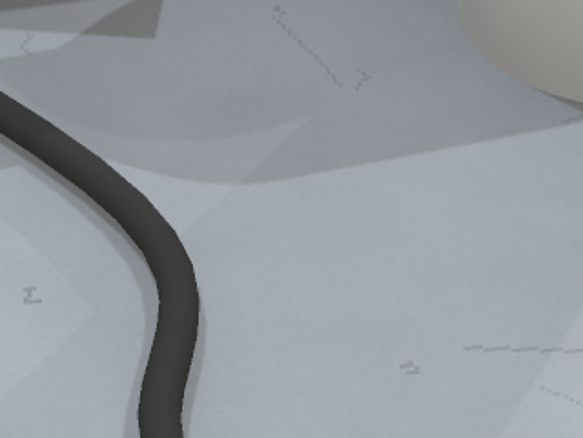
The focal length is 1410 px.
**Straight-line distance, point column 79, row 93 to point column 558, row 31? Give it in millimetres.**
91

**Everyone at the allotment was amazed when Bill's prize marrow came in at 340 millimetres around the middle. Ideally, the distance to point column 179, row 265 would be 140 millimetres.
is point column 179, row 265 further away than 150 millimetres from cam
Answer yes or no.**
yes

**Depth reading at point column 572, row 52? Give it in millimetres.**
269

